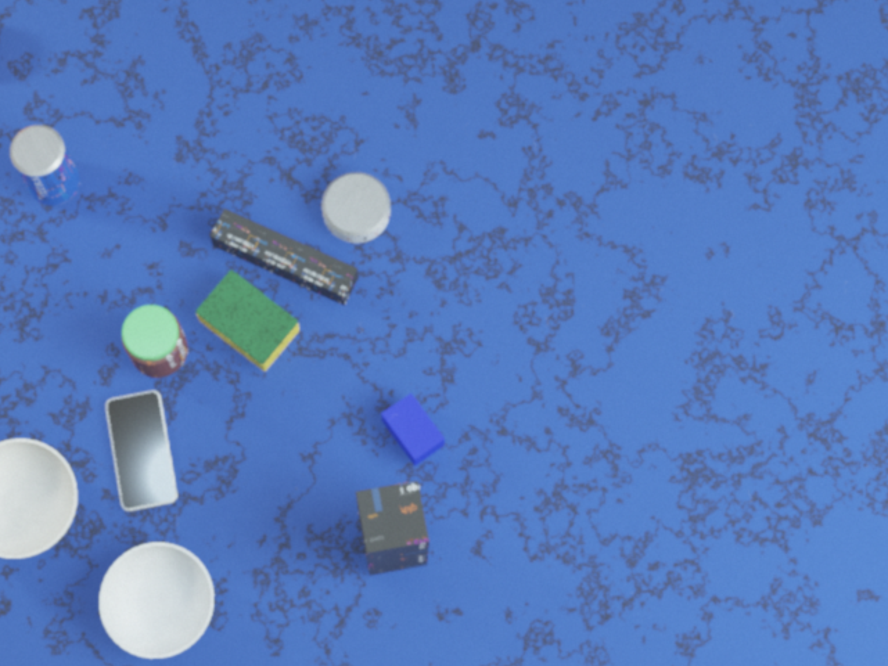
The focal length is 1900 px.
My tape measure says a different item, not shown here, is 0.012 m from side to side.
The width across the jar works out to 0.07 m.
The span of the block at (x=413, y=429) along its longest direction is 0.07 m.
